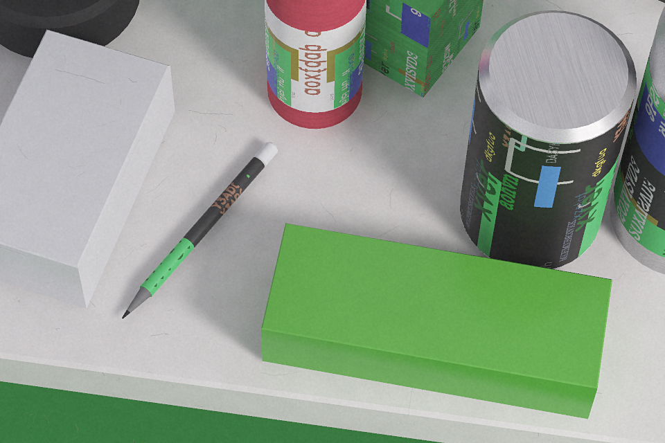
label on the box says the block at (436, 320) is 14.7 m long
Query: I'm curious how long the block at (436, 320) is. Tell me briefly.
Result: About 14.7 centimeters, going by the photo. Is 14.7 m a typo?
